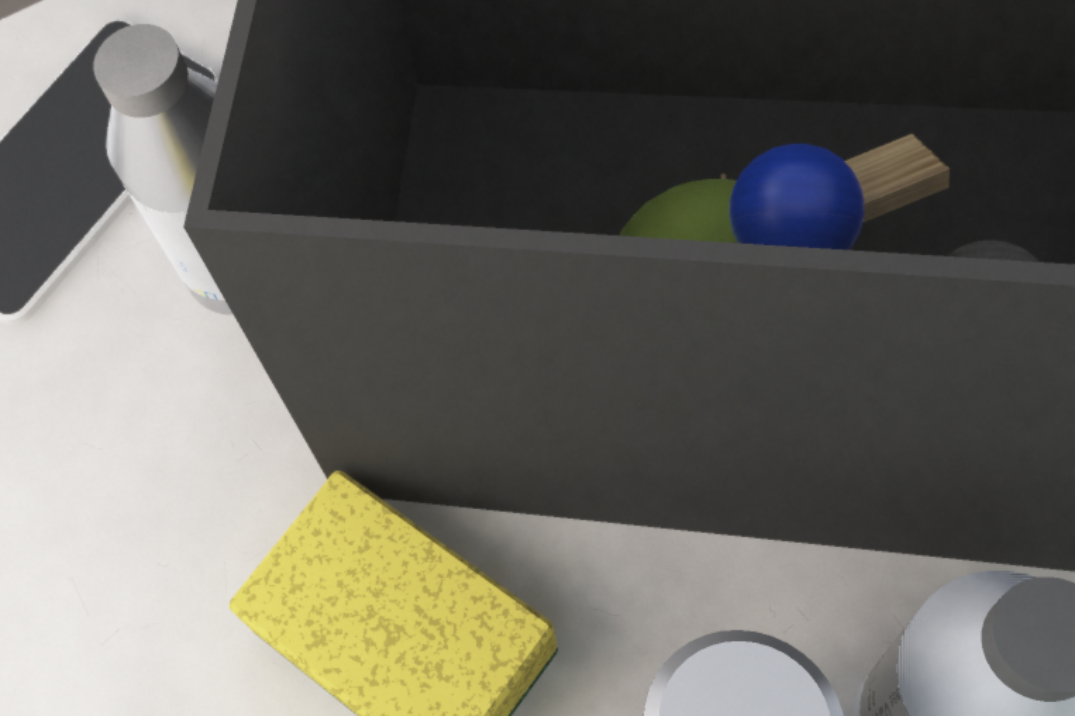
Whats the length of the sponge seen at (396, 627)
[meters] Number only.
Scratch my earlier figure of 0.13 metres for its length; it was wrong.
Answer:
0.104
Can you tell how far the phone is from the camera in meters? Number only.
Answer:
0.637
